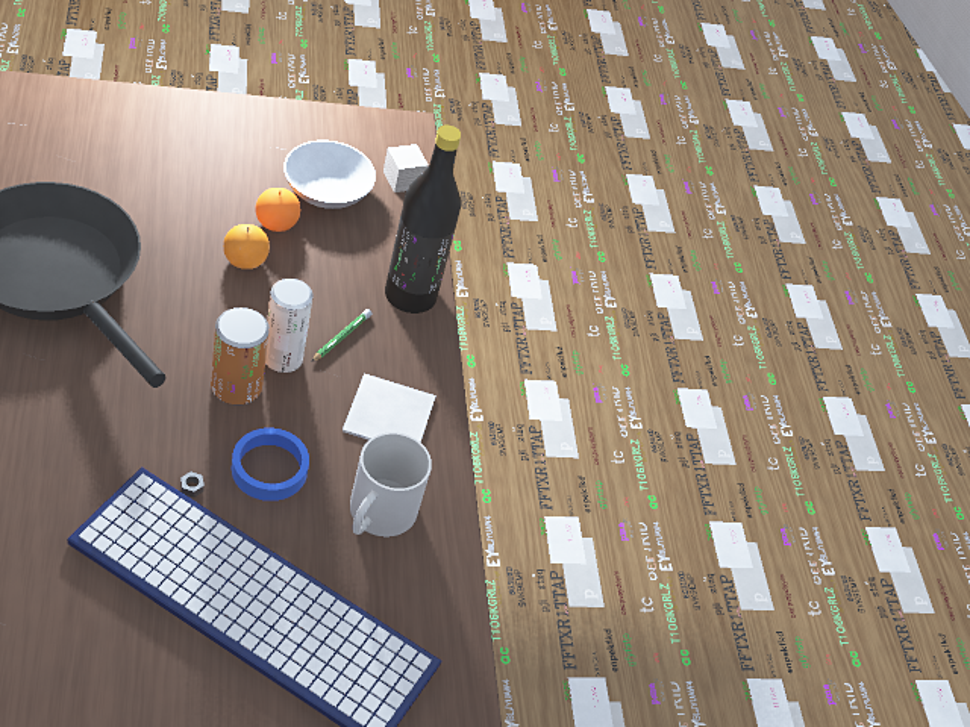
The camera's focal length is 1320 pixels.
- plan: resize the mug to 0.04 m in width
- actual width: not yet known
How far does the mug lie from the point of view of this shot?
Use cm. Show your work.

True span ~ 8.1 cm
Edge pixels: (355, 478), (421, 493)
Span in pixels = sqrt((421 - 355)**2 + (493 - 478)**2) = 68 px
Distance from the camera = focal length * true span / span in pixels = 1320 * 8.1 / 68 = 157.2 cm
